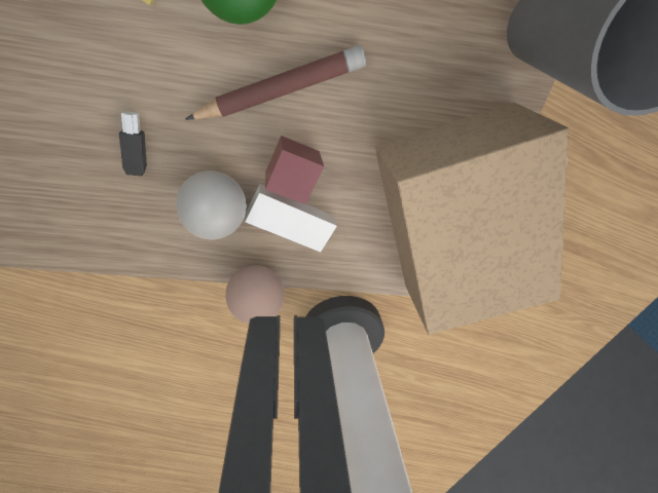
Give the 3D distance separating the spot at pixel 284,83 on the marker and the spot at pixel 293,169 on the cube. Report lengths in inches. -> 2.5 inches.
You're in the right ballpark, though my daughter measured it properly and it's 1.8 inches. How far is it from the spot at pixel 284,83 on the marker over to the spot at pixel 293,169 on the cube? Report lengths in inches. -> 1.8 inches.
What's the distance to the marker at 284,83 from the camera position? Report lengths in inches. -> 8.6 inches.
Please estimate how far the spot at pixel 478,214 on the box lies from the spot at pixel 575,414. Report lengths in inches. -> 62 inches.
